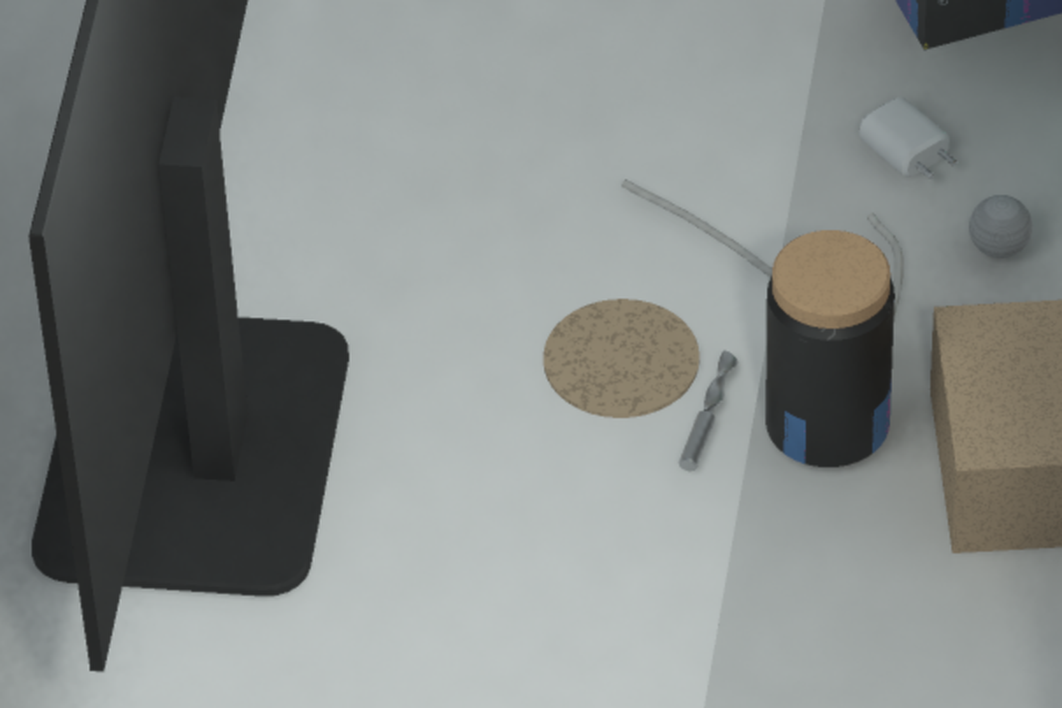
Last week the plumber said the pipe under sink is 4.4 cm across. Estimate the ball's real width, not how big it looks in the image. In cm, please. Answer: 4
